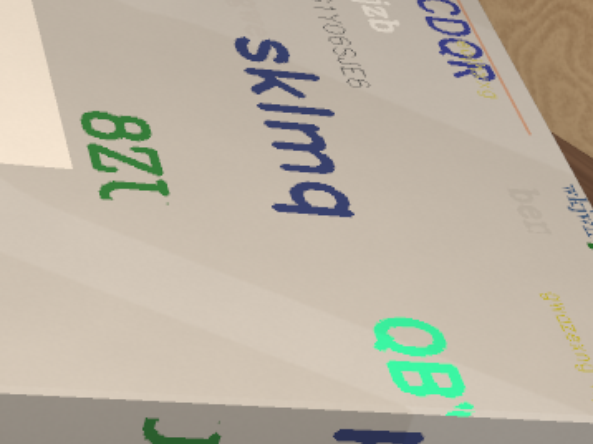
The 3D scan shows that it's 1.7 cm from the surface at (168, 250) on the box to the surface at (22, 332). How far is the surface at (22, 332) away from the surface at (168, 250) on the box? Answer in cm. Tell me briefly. From what you told me, 1.7 cm.
